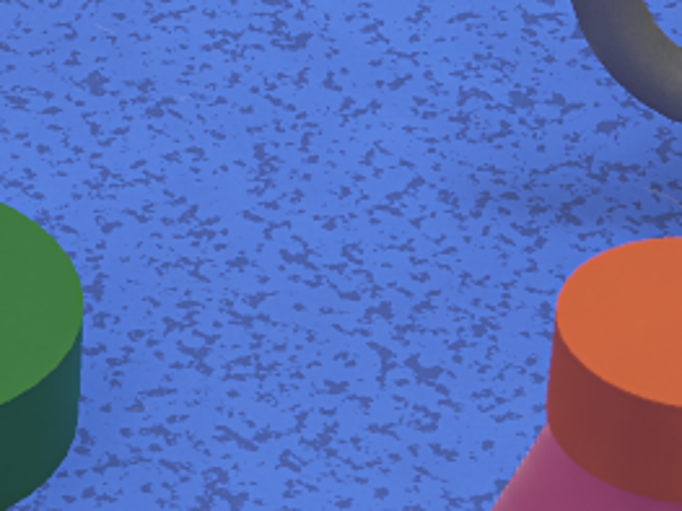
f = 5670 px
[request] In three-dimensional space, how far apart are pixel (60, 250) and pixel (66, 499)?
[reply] My estimate is 36 millimetres.
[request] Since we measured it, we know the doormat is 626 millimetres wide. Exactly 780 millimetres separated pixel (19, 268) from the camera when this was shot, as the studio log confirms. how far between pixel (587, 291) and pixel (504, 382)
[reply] 190 millimetres
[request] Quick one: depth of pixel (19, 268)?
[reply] The camera is 780 millimetres from pixel (19, 268).
